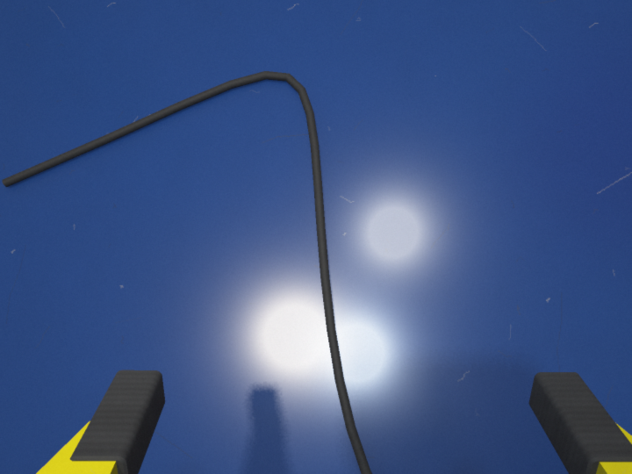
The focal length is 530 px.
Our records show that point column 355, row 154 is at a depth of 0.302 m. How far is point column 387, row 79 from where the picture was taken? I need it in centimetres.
31.2
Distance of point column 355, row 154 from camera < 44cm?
yep
